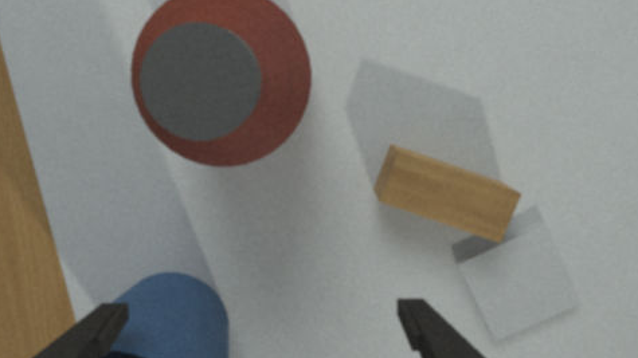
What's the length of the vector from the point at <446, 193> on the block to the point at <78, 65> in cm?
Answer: 18
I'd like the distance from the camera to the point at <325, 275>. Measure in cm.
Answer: 27.7
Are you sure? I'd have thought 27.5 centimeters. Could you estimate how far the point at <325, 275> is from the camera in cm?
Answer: 27.7
